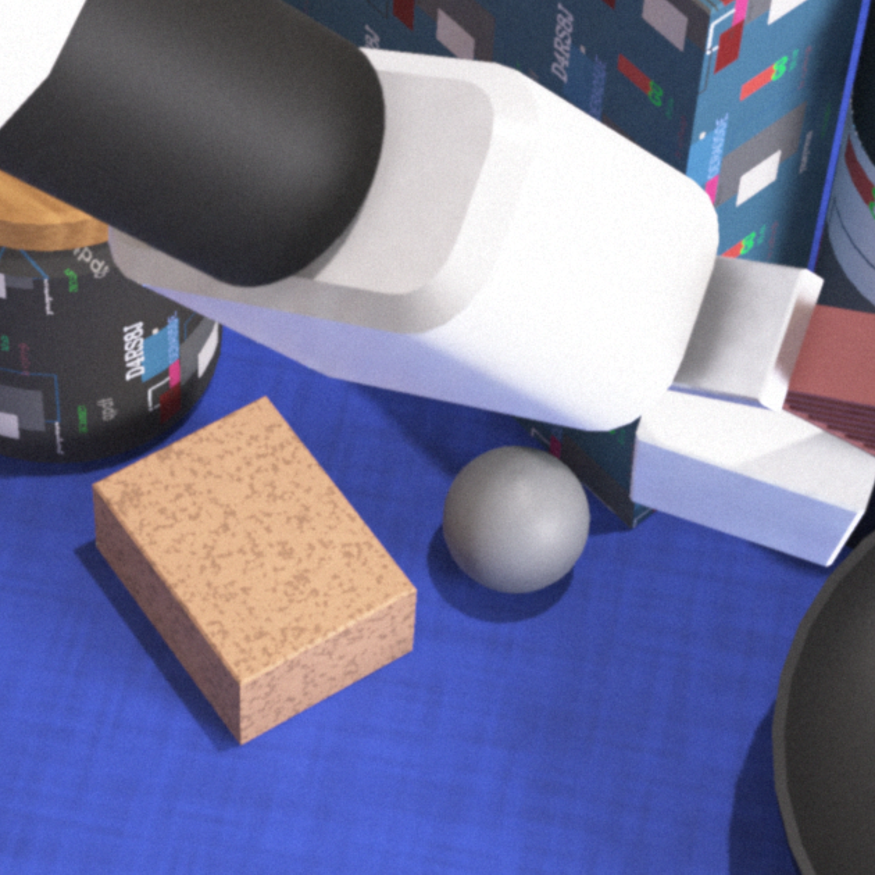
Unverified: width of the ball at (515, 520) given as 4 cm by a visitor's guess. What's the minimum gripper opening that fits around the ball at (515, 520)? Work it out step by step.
Depth ≈ 96.0 cm
Endpoints: (450, 552), (581, 486)
Apparent size = √((581 − 450)² + (552 − 486)²) = 147 px
Focal length ≈ 3590 px
Real size = depth × apparent size / focal length = 96.0 × 147 / 3590 = 3.9 cm
